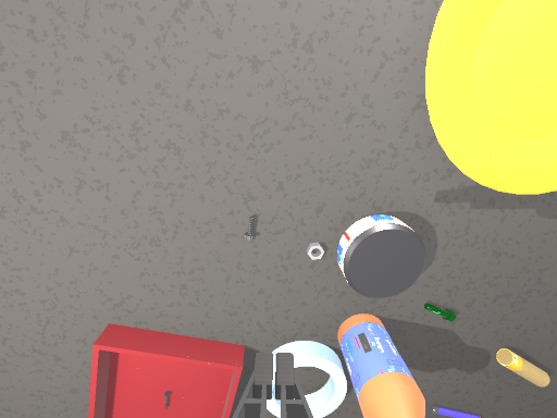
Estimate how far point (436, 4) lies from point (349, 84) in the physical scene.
96 millimeters
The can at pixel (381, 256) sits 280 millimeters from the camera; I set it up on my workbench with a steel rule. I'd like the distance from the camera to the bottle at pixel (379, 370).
268 millimeters
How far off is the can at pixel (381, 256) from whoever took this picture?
280 millimeters
